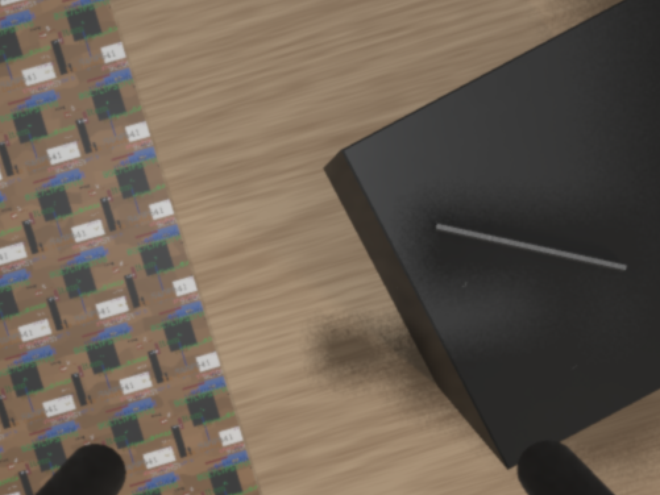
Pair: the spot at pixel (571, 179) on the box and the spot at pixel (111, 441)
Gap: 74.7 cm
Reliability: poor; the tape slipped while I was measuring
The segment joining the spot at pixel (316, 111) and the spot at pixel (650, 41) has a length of 14.4 cm.
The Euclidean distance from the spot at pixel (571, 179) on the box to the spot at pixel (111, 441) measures 119.1 cm.
